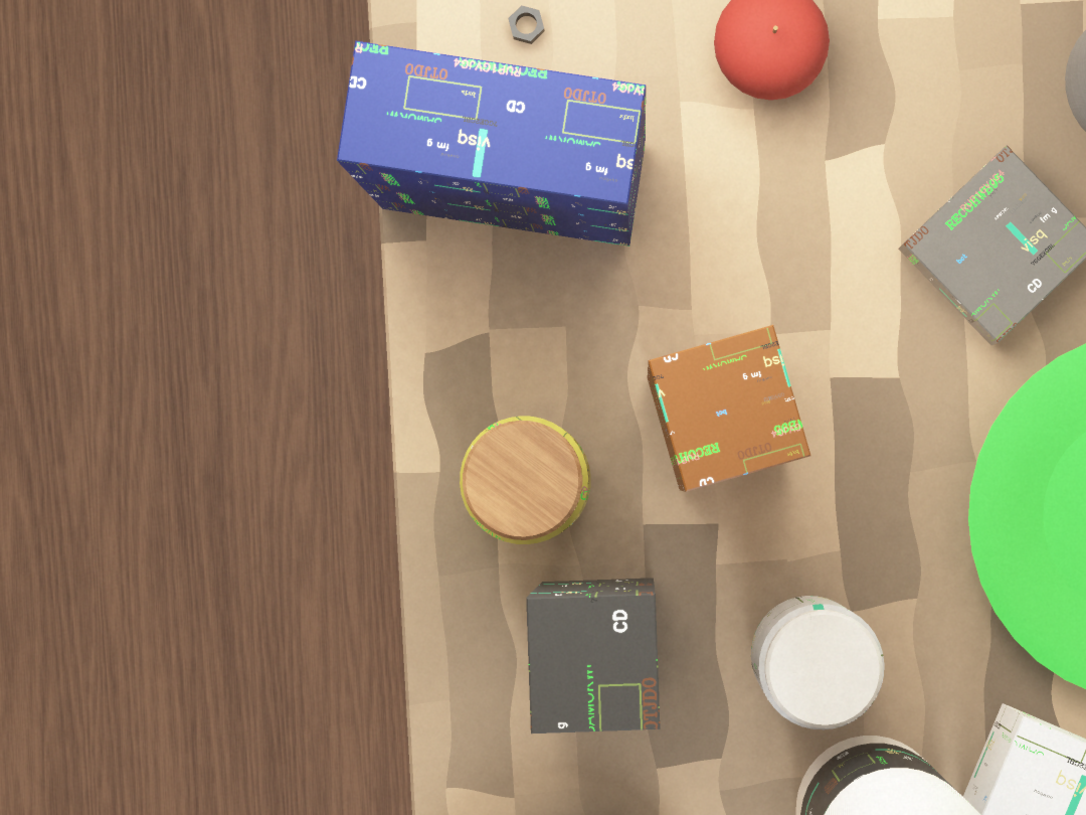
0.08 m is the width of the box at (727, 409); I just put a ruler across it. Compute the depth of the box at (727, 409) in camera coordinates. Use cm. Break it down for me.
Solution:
True size ≈ 8.0 cm (from the question)
Endpoints: (662, 427), (791, 390)
Apparent size = √((791 − 662)² + (427 − 390)²) = 134 px
Focal length ≈ 2310 px
Depth = focal length × true size / apparent size = 2310 × 8.0 / 134 = 137.9 cm
